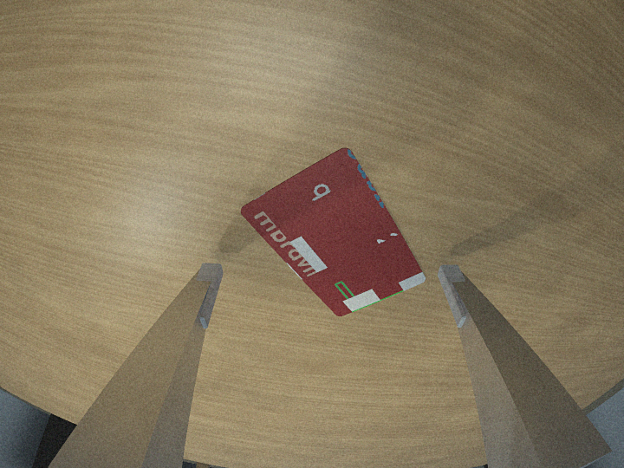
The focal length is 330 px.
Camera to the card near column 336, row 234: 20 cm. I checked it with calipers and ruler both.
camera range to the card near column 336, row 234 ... 20 cm.
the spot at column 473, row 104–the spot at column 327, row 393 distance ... 32.2 cm.
